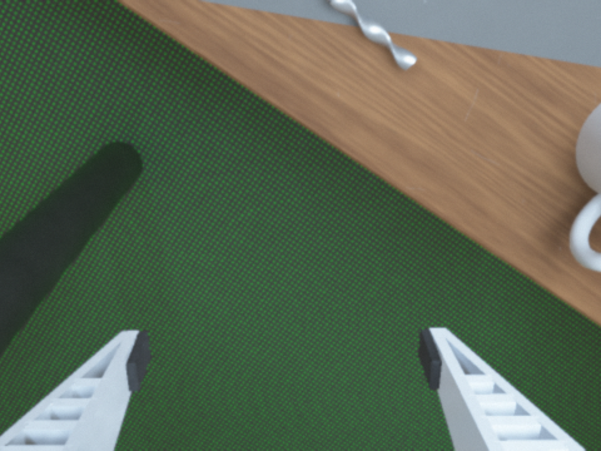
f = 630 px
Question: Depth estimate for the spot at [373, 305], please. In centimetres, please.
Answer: About 136.8 cm from the camera.

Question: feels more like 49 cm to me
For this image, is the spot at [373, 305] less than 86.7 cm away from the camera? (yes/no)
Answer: No.

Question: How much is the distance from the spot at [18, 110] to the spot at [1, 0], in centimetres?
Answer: Just about 19.9 cm.

